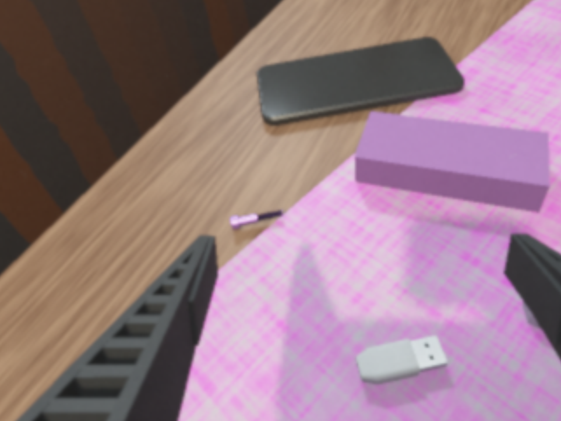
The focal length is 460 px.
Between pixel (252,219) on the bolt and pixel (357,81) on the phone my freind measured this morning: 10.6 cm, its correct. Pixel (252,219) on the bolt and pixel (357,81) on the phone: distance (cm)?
10.6 cm.
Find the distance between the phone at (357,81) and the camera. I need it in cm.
Around 25.1 cm.
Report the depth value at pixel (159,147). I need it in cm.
Around 25 cm.
